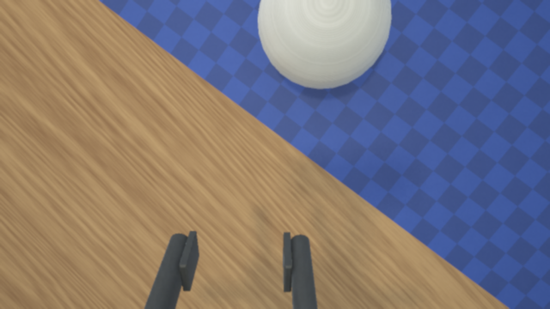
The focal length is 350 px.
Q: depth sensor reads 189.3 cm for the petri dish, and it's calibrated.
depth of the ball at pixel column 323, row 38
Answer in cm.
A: 16.1
